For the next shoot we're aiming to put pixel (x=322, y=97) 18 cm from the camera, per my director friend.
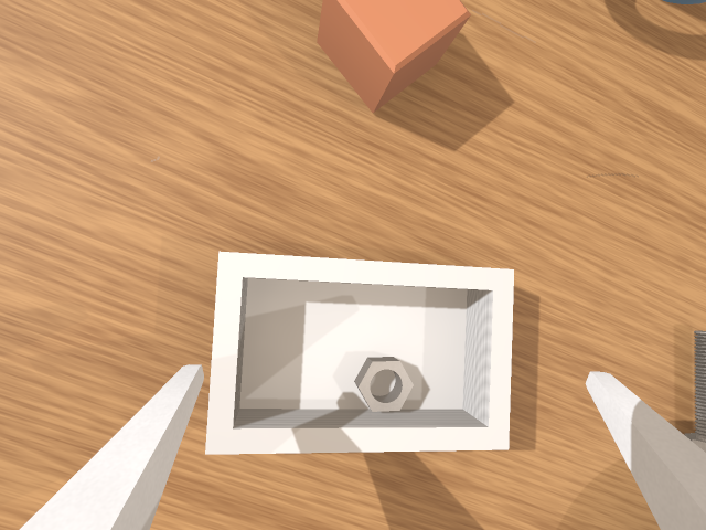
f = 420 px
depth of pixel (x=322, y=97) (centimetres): 15
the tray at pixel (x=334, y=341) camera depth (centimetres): 14
